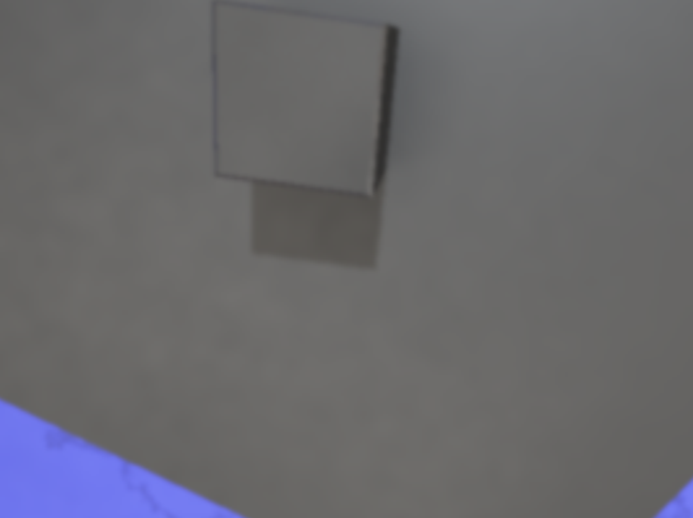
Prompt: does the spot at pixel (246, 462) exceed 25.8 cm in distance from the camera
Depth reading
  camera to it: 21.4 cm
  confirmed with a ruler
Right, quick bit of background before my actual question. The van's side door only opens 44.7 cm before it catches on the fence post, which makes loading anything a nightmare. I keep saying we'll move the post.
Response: no

